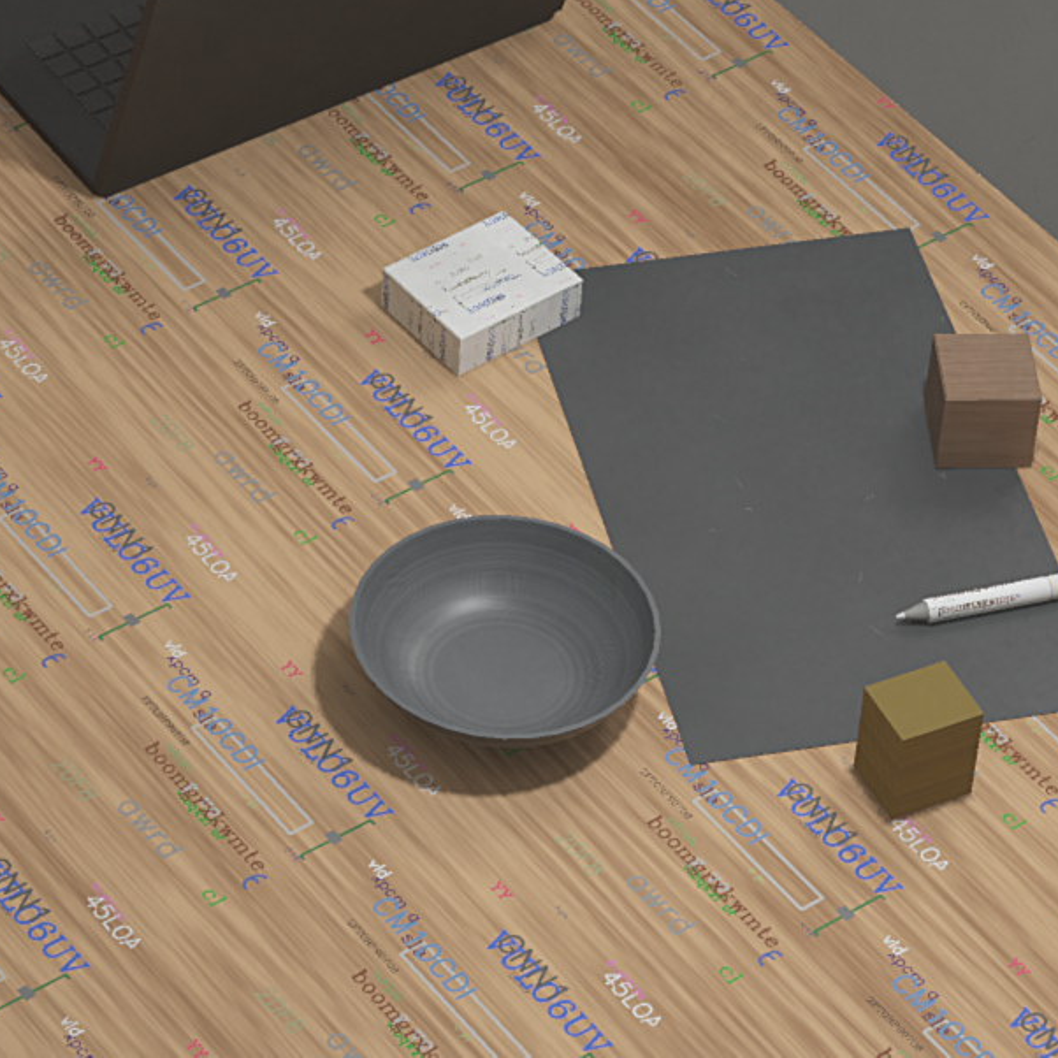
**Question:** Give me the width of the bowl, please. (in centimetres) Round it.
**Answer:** Approximately 16 cm

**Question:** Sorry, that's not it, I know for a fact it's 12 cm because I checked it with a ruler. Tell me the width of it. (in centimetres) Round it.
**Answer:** 12 cm

